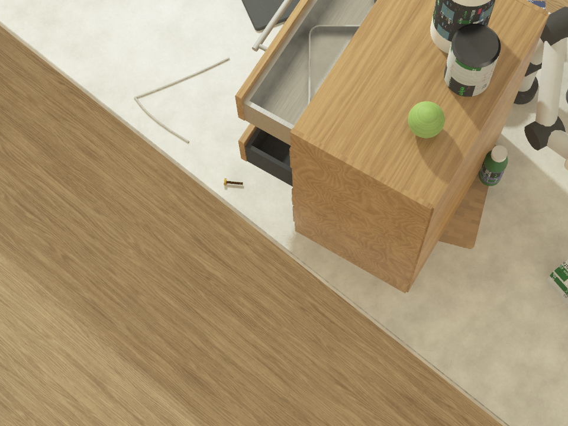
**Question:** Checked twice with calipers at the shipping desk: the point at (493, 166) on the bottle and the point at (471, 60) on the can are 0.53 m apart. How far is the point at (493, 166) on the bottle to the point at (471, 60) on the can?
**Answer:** 0.53 m.

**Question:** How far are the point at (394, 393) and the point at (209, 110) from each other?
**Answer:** 0.93 m.

